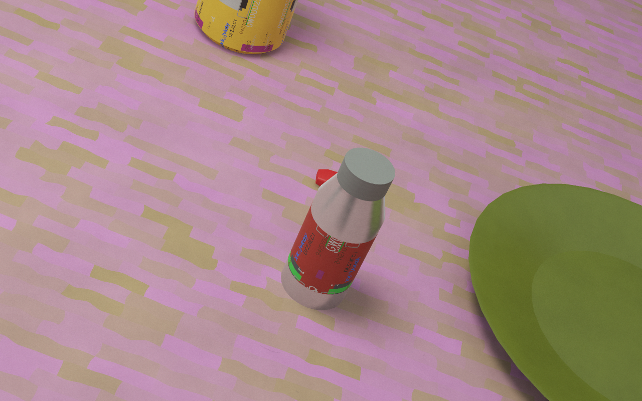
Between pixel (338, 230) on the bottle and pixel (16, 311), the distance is 17.9 cm.
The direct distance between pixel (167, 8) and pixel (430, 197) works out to 26.5 cm.
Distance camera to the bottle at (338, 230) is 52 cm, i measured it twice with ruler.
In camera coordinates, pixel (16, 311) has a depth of 49.2 cm.
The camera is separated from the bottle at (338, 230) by 52 cm.
